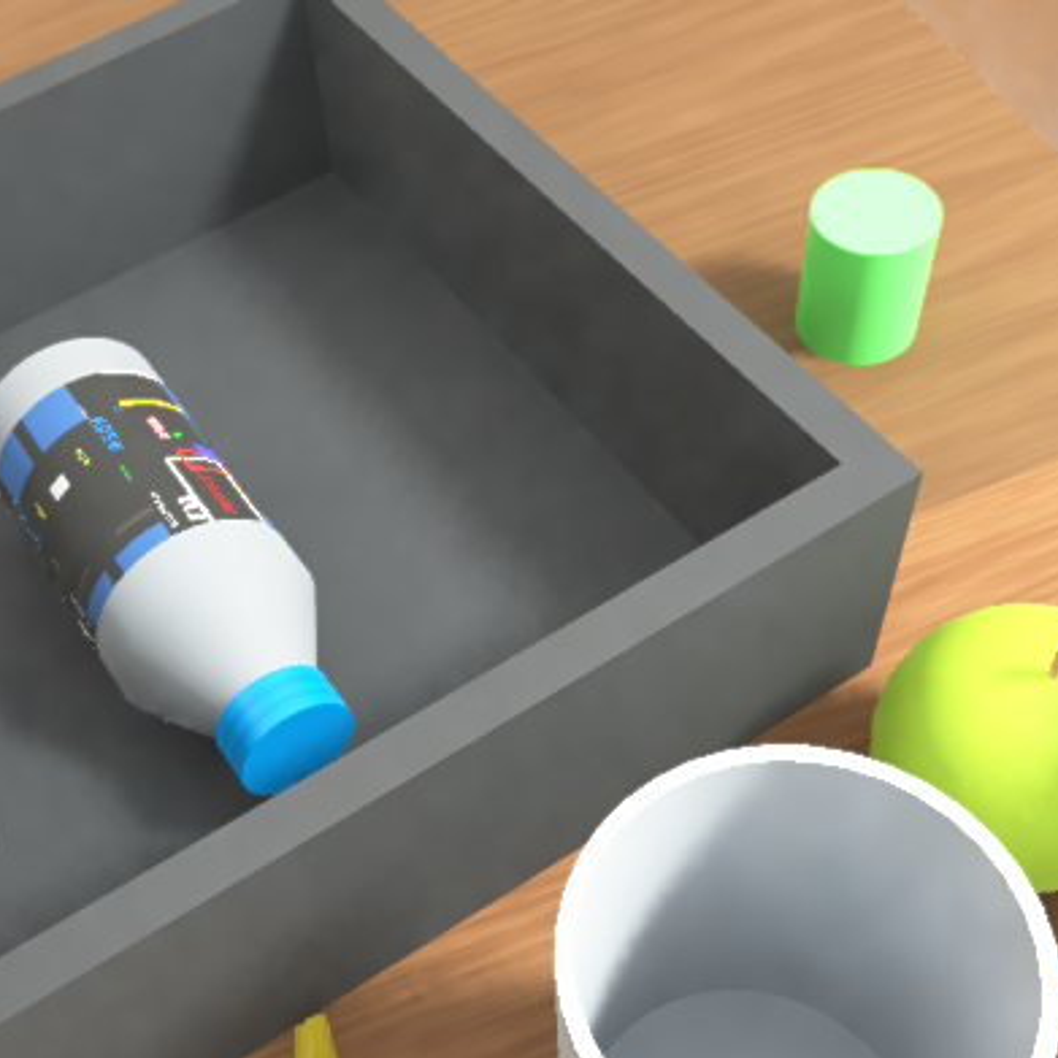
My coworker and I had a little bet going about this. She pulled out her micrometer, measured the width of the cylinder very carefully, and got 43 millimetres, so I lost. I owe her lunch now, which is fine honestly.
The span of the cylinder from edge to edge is 43 millimetres.
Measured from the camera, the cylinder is 561 millimetres away.
